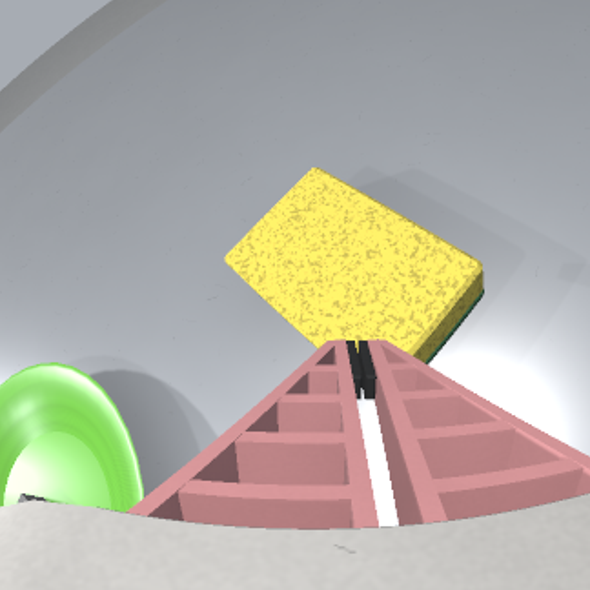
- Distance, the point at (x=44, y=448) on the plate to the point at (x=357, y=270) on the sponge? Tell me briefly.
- About 22 centimeters apart.
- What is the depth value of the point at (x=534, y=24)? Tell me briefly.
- Roughly 25 centimeters.
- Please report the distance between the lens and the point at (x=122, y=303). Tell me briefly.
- The depth is 28 centimeters.
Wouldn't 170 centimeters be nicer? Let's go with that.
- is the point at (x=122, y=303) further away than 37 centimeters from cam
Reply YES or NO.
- NO
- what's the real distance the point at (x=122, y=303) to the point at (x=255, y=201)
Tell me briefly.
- 11 centimeters
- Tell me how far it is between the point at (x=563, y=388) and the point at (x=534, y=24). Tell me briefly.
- Estimated: 26 centimeters.
